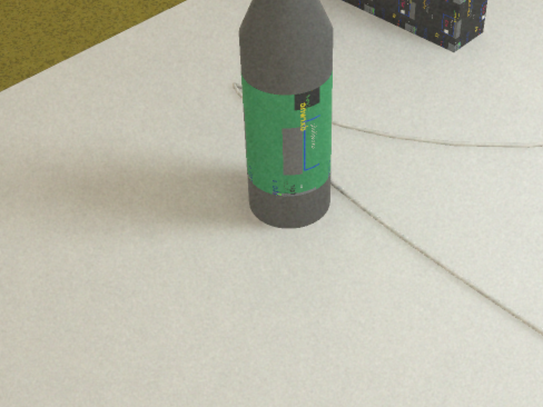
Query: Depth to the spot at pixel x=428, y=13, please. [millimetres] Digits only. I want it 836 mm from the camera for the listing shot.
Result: 1065
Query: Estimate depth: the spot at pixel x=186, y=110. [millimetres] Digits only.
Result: 1006
